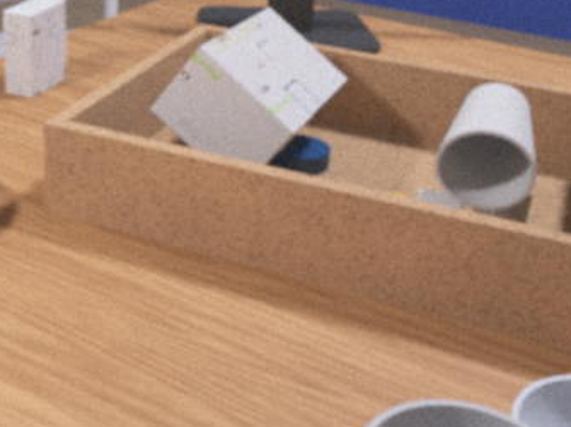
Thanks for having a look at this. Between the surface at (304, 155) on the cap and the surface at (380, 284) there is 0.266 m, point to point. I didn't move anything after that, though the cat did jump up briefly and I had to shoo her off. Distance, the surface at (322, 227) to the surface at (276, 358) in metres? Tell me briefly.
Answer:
It comes to 0.143 m.
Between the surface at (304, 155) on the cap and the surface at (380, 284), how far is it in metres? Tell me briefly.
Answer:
You said it's 0.266 m.
